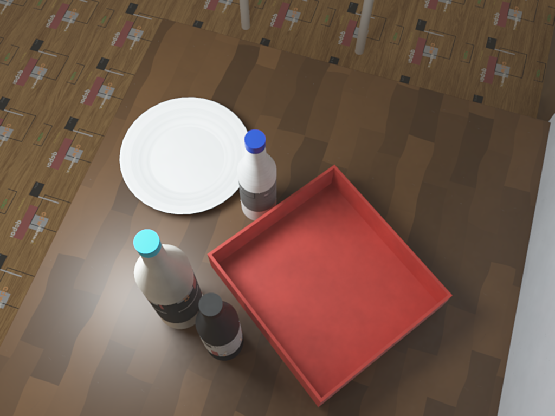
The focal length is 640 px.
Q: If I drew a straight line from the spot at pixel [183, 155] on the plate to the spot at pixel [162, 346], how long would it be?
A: 33.7 cm
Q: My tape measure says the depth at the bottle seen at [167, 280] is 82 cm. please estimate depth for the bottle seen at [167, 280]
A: 82 cm
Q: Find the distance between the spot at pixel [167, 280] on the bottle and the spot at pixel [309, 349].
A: 28.9 cm
